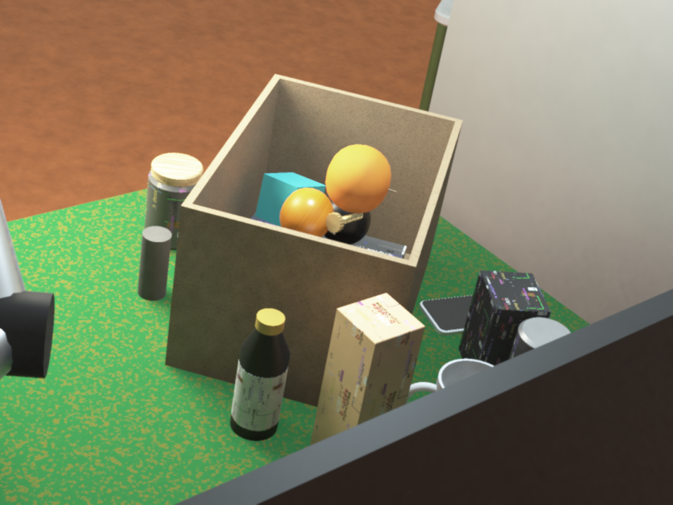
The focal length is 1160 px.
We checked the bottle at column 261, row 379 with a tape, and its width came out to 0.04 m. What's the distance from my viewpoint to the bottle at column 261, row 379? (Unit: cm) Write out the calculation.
Actual size ≈ 4.0 cm (as stated)
Edge pixels: (236, 370), (285, 378)
Size in pixels = sqrt((285 - 236)^2 + (378 - 370)^2) = 50 px
Depth = focal length * actual size / size in pixels = 1160 * 4.0 / 50 = 92.8 cm
